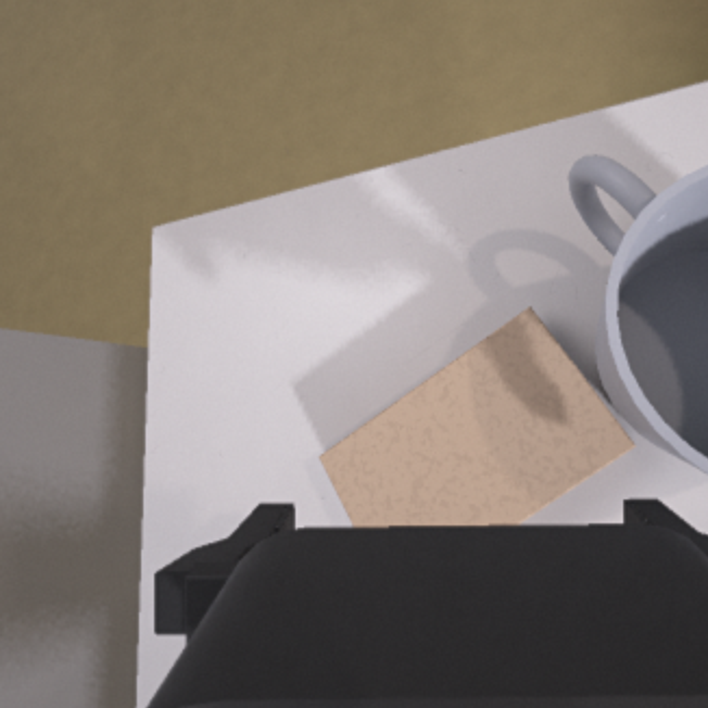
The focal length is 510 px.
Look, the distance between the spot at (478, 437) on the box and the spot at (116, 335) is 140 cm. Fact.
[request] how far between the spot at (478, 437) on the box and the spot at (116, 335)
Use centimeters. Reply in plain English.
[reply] Straight-line distance, the spot at (478, 437) on the box to the spot at (116, 335): 140 cm.
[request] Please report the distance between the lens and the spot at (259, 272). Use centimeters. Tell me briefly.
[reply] The scene depth at the spot at (259, 272) is 29.5 cm.
